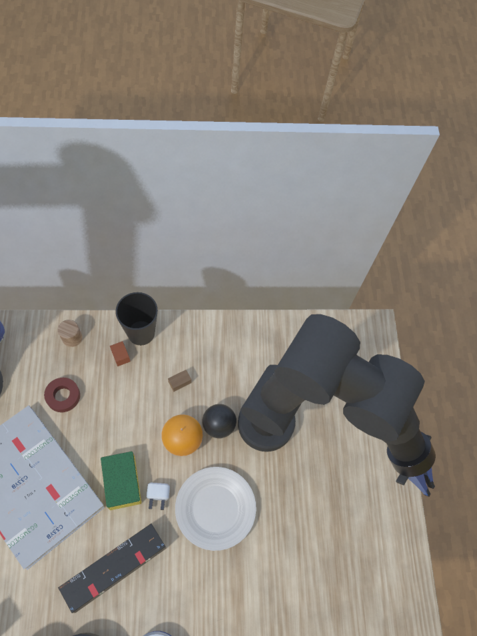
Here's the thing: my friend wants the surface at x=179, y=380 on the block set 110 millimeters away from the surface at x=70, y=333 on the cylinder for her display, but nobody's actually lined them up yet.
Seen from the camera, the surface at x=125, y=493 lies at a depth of 1114 millimeters.
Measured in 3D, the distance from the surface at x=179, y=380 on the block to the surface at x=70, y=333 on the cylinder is 239 millimeters.
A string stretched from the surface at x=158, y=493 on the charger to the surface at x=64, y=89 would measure 1945 millimeters.
